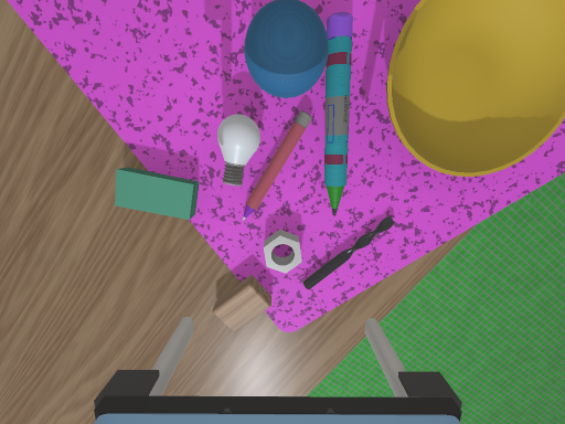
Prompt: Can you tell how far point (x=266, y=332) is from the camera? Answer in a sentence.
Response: I'd estimate 0.266 meters.

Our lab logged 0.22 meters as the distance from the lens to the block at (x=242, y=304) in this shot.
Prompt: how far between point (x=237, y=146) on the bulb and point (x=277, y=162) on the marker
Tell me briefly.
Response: 0.036 meters

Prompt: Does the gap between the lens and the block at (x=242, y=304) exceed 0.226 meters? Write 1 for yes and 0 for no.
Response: 0

